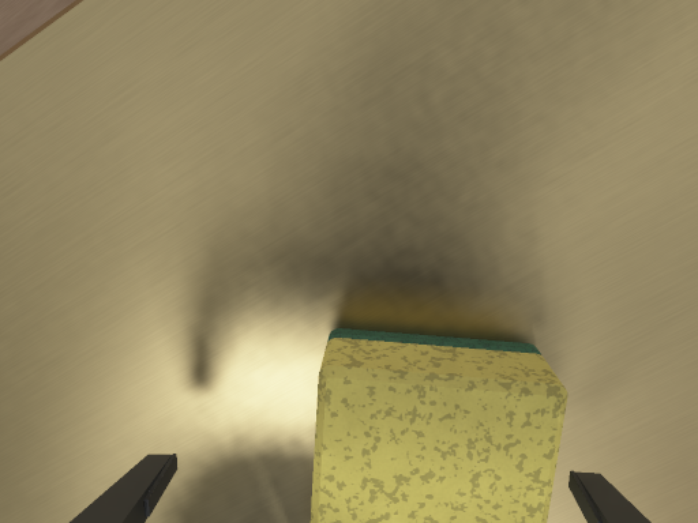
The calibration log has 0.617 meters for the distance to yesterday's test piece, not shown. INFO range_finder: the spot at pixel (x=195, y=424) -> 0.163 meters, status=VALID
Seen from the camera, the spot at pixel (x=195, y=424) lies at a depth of 0.163 meters.
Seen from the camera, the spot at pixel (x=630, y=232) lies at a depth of 0.144 meters.
